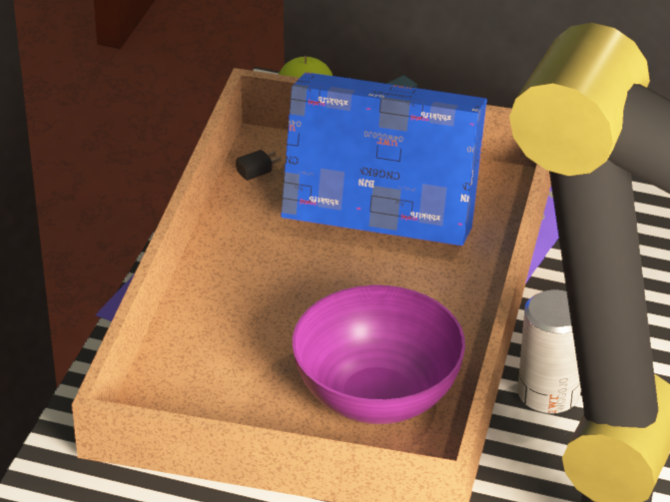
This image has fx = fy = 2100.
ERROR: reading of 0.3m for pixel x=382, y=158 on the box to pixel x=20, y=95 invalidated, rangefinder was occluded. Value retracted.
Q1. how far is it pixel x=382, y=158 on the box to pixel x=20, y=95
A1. Just about 0.69m.

